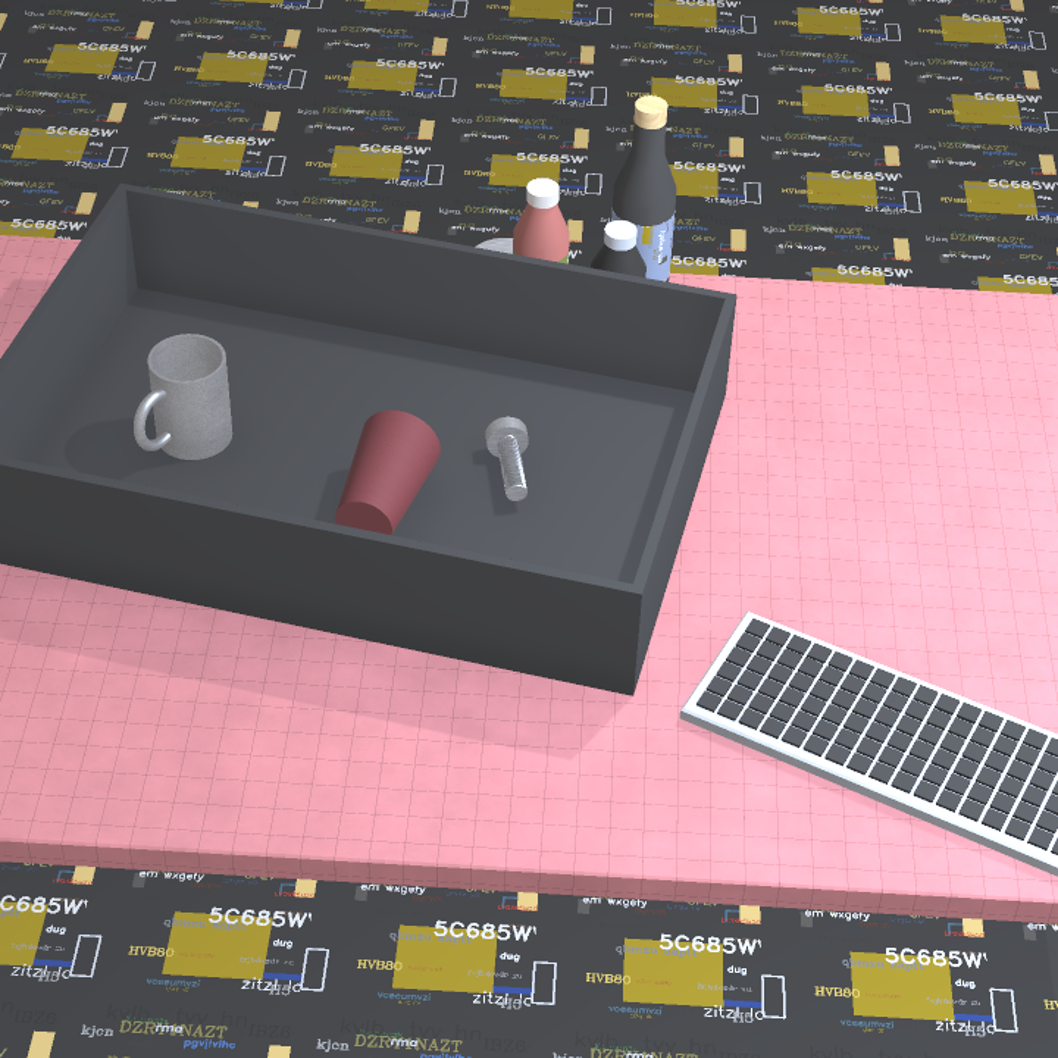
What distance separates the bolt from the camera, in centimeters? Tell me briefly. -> Roughly 202 cm.
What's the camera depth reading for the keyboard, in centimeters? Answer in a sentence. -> It's 180 cm away.
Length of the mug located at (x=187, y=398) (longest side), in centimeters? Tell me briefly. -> 11 cm or so.
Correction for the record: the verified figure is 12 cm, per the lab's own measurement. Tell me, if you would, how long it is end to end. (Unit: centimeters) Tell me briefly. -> Using the given value, 12 cm.
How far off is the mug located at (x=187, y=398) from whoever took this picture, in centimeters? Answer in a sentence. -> The camera is 212 cm from the mug located at (x=187, y=398).
